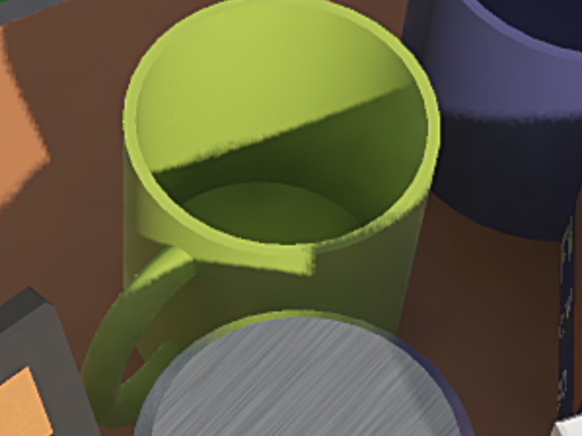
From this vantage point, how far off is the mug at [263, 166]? 60.1 cm
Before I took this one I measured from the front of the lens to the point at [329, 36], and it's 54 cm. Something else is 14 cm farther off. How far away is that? 68 cm
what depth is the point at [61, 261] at 58.8 cm
